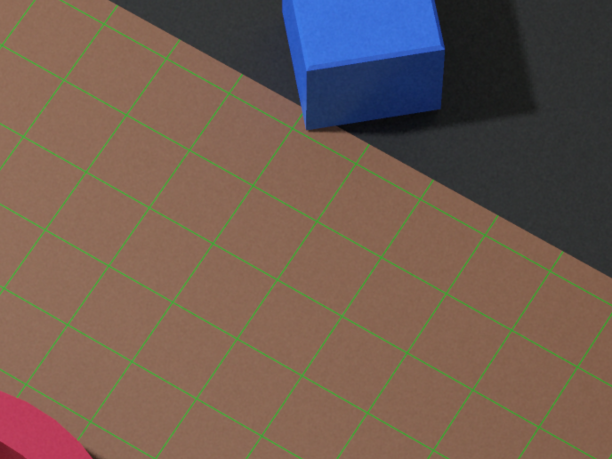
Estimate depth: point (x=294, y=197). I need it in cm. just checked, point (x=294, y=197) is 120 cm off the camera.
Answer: 120
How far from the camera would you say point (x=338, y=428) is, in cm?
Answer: 117.2
